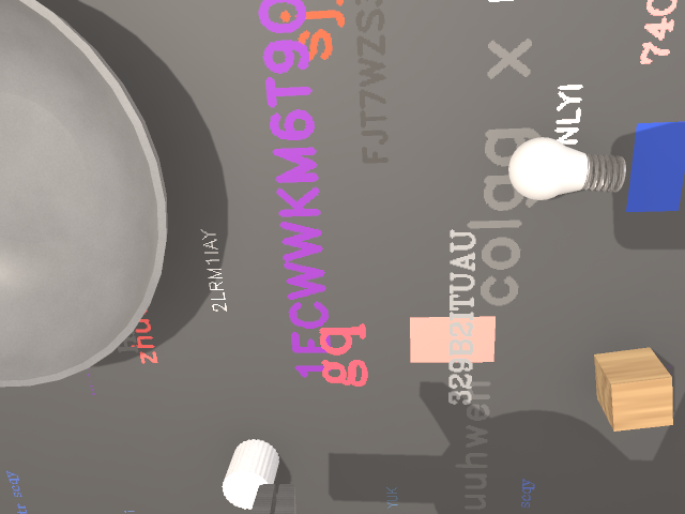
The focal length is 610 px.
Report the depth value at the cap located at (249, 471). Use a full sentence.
In camera coordinates, the cap located at (249, 471) has a depth of 28.4cm.
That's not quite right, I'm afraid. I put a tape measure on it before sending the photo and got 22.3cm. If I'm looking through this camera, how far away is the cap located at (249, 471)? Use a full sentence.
The distance between the lens and the cap located at (249, 471) is 22.3cm.
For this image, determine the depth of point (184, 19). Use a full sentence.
Along the camera's viewing axis, point (184, 19) is 18.2cm out.
